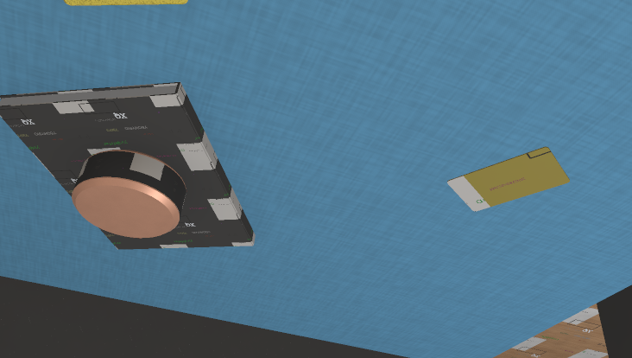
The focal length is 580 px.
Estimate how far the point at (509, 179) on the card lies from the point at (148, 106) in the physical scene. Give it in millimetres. Approx. 290 mm.
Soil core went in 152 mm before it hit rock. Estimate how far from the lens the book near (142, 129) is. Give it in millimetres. Approx. 443 mm.
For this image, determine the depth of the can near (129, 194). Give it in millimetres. Approx. 452 mm.
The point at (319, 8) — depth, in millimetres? Approx. 358 mm.
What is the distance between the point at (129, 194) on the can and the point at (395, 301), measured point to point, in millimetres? Approx. 355 mm.
